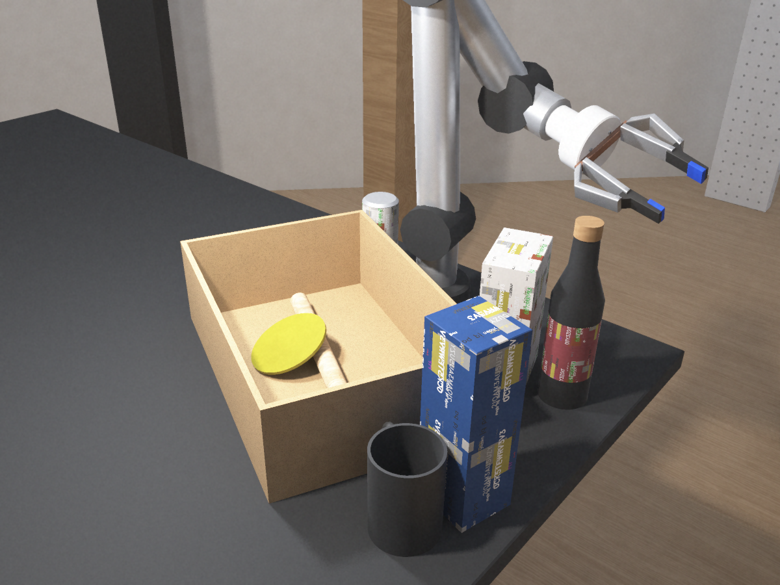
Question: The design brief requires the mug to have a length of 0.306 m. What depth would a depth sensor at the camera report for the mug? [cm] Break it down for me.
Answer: Physical span ≈ 12.2 cm
Endpoints: (407, 423), (407, 556)
Apparent span = 556 − 423 = 133 px
Focal length ≈ 760 px
Depth = focal length × physical span ÷ apparent span = 760 × 12.2 ÷ 133 = 69.7 cm
